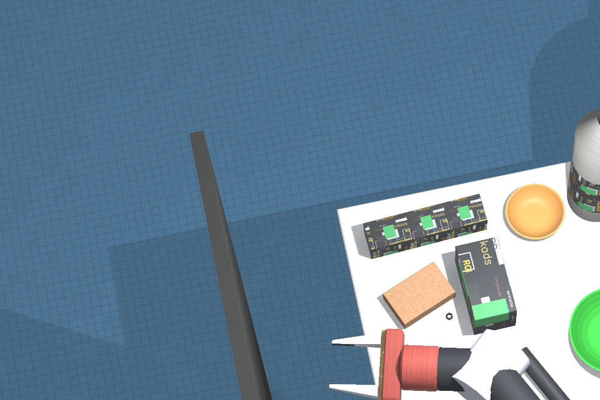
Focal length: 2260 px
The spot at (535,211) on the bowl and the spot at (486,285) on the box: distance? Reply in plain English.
Close to 18 centimeters.

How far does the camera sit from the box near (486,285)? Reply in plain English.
Estimated at 336 centimeters.

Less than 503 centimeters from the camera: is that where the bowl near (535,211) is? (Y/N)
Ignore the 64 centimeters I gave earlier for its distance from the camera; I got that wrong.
Y

